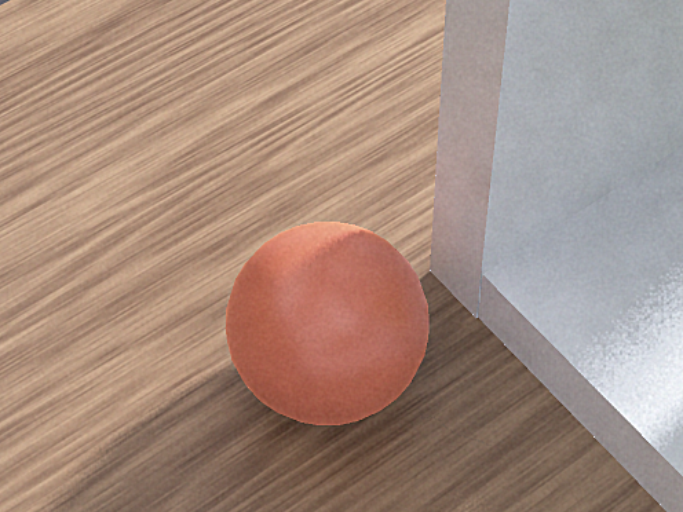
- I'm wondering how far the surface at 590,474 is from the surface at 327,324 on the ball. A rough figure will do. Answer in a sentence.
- A straight line from the surface at 327,324 on the ball to the surface at 590,474 would be 6 centimeters long.
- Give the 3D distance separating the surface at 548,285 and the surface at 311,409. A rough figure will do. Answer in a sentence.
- As the crow flies, the surface at 548,285 to the surface at 311,409 is 6 centimeters.
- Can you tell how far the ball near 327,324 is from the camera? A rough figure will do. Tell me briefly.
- The ball near 327,324 is at a depth of 29 centimeters.
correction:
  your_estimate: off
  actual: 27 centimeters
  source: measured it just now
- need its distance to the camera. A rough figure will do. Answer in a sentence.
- The distance from the camera to the ball near 327,324 is 27 centimeters.
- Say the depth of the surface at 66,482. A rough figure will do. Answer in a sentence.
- The surface at 66,482 has a depth from the camera of 29 centimeters.
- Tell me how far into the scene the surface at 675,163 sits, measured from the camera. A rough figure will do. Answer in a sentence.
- The surface at 675,163 has a depth from the camera of 32 centimeters.
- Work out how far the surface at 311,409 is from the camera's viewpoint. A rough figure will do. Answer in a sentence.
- The camera sees the surface at 311,409 at a depth of 28 centimeters.
